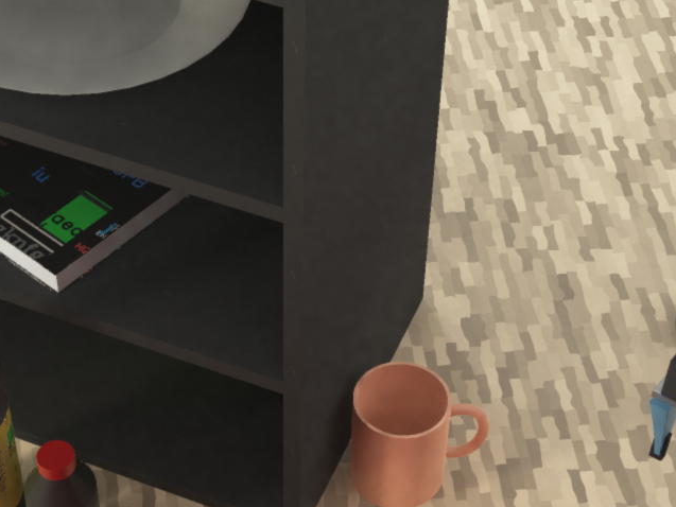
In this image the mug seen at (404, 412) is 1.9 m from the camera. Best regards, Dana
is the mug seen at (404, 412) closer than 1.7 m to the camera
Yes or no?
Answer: No.
